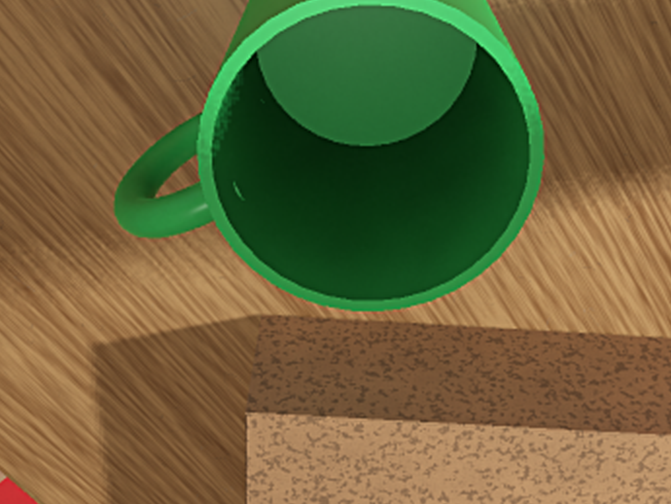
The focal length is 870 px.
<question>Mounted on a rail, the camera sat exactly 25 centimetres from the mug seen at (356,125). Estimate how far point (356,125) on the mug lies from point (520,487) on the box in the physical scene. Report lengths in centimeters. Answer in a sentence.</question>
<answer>I get 11.6 centimeters.</answer>
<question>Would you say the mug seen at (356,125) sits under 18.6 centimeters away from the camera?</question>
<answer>nope</answer>
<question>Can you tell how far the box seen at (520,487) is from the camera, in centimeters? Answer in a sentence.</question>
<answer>The camera is 25.3 centimeters from the box seen at (520,487).</answer>
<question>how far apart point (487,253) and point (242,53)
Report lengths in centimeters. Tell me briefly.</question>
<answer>6.2 centimeters</answer>
